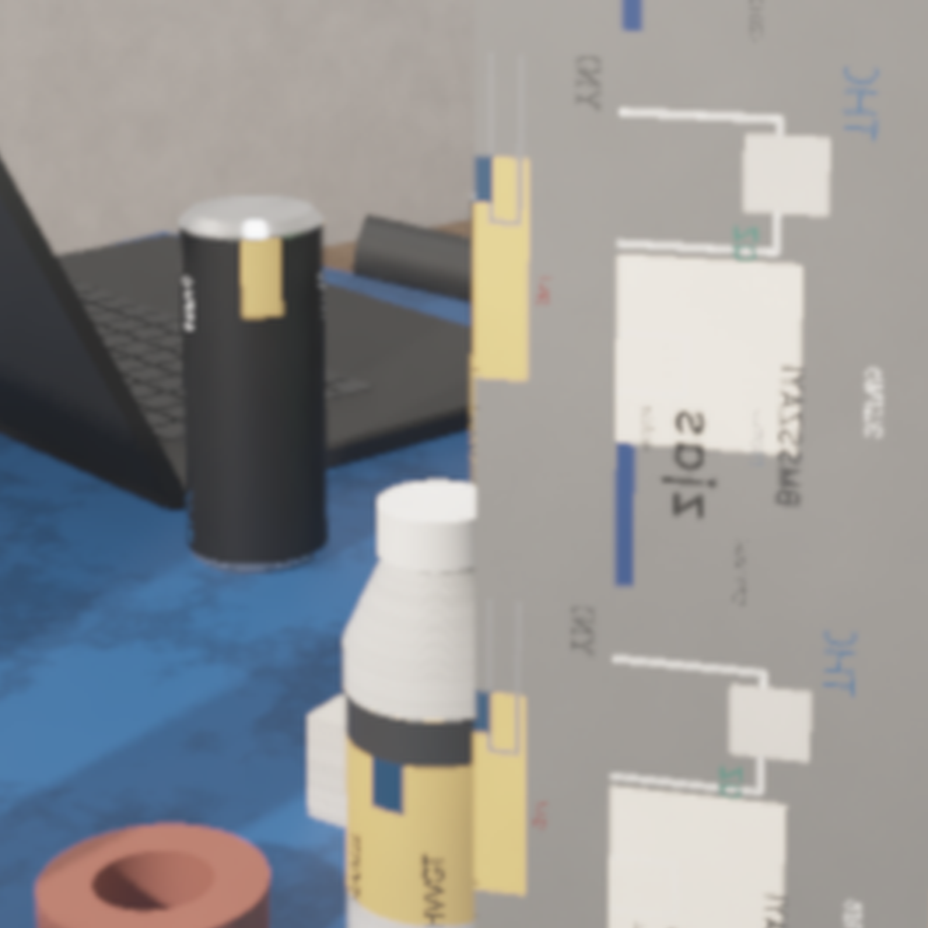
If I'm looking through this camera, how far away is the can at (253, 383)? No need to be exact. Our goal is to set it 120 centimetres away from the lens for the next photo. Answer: 85 centimetres
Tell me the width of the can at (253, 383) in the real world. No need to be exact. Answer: 5 centimetres
